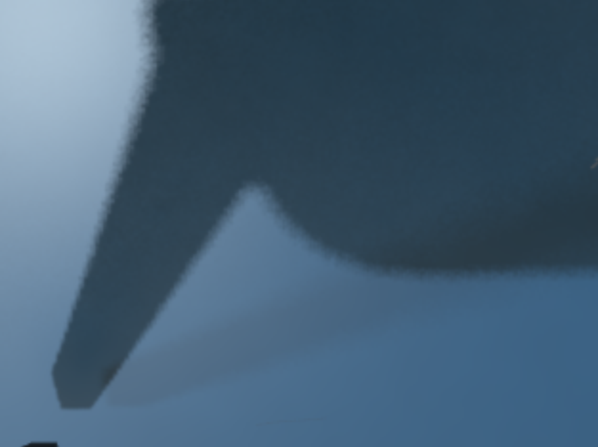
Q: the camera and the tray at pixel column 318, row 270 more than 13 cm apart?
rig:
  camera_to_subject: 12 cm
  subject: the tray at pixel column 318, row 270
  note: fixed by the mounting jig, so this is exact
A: No.
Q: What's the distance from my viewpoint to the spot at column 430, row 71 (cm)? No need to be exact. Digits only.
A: 10
